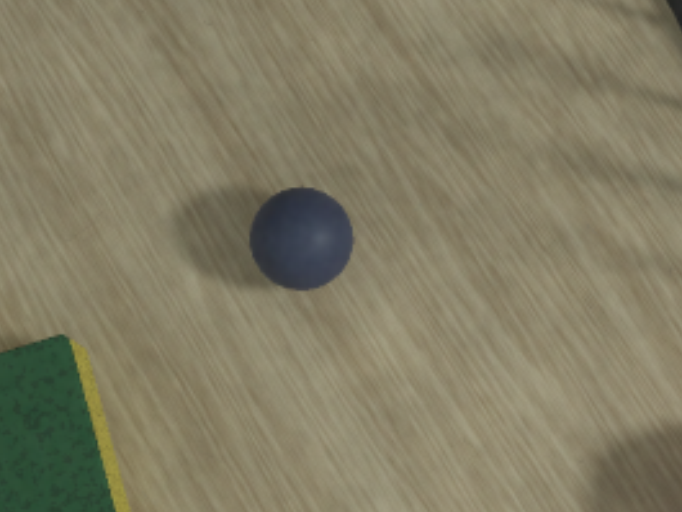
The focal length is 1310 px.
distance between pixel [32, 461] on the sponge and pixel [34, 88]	0.17 m
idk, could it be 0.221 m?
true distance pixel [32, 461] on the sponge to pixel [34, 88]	0.17 m
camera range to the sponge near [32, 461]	0.513 m
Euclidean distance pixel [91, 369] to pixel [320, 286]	0.103 m
